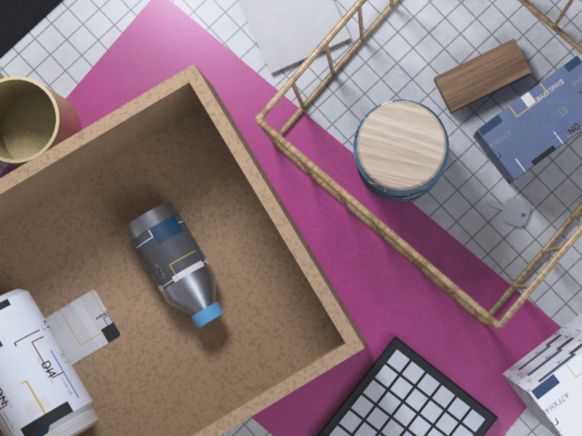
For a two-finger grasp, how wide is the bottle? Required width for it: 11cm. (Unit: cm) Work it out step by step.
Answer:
Depth ≈ 158.6 cm
Edge pixels: (155, 281), (202, 253)
Span in pixels = √((202 − 155)² + (281 − 253)²) = 55 px
Focal length ≈ 1630 px
True span = depth × span in pixels / focal length = 158.6 × 55 / 1630 = 5.4 cm
